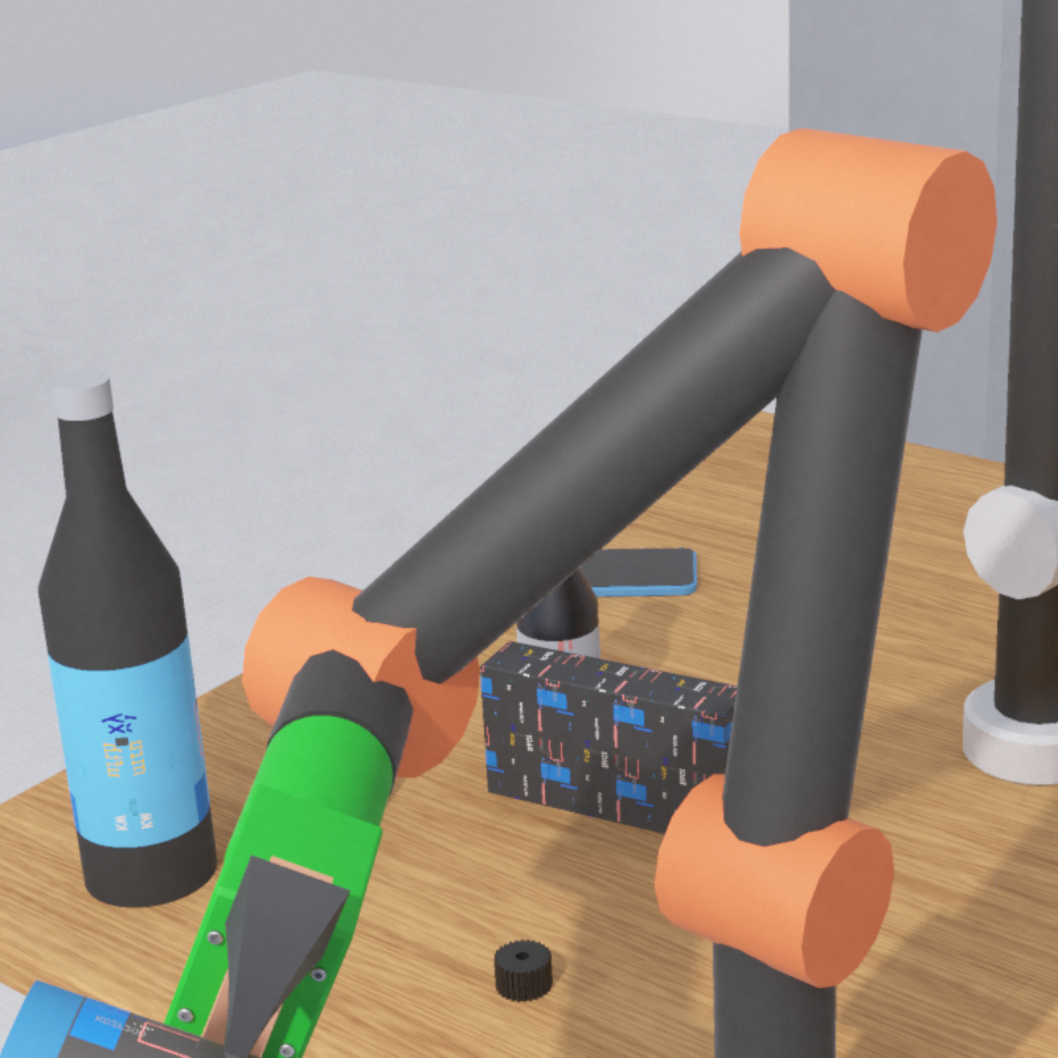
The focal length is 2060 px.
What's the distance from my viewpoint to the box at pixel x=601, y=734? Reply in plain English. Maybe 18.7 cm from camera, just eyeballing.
The box at pixel x=601, y=734 sits about 120.1 cm away.

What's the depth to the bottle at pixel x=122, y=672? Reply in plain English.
Estimated at 109.9 cm.

